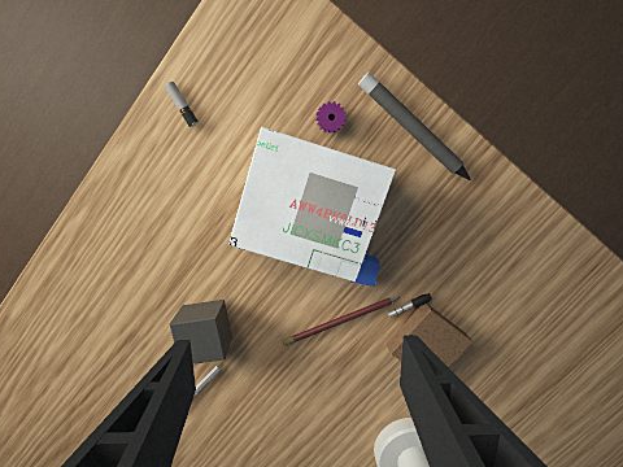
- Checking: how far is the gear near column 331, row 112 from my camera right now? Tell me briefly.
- Roughly 37.2 cm from the viewpoint.
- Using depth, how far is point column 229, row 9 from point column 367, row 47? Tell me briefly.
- Looks like 13.7 cm.
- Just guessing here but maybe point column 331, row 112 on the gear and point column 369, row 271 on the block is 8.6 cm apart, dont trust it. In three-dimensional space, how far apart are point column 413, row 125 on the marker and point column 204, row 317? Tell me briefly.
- ~28.1 cm
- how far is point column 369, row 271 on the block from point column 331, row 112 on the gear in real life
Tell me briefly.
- About 16.3 cm, straight-line.
